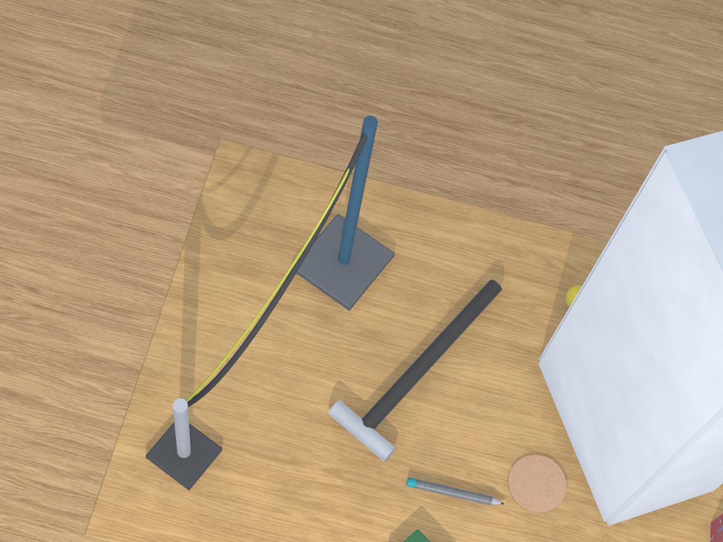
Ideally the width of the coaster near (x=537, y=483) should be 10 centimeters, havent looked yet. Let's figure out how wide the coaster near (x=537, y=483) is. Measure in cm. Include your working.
Distance ≈ 201.7 cm
Opposite edges: (508, 484), (566, 484)
Span in the image = 566 − 508 = 58 px
Focal length ≈ 1360 px
Physical span = distance × span in the image ÷ focal length = 201.7 × 58 ÷ 1360 = 8.6 cm
